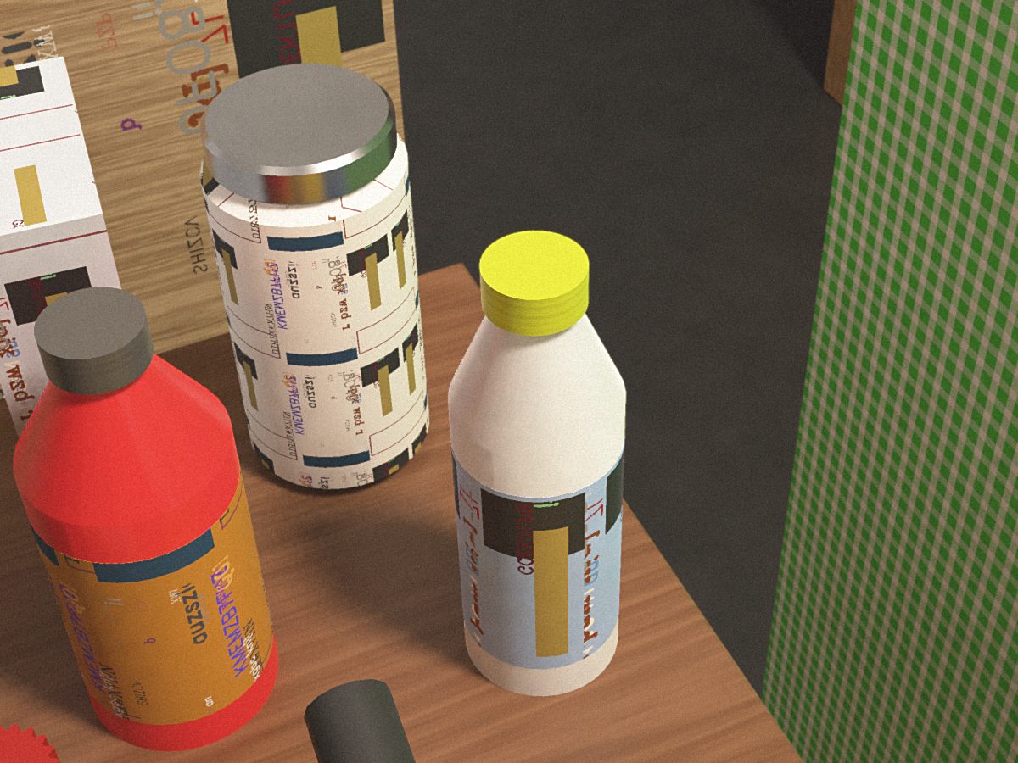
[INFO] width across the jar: 6.7 cm
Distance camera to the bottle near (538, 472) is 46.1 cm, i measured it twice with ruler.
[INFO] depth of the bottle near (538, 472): 46.1 cm
